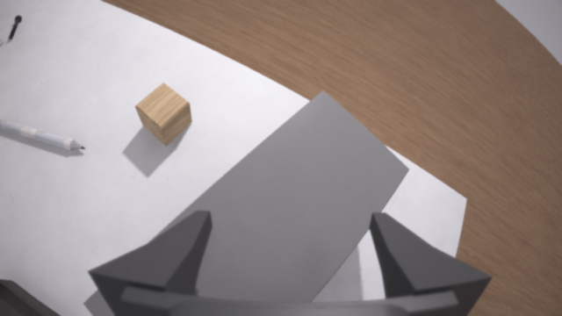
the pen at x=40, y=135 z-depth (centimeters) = 21.5
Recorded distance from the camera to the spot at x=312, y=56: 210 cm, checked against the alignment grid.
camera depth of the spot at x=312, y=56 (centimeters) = 210
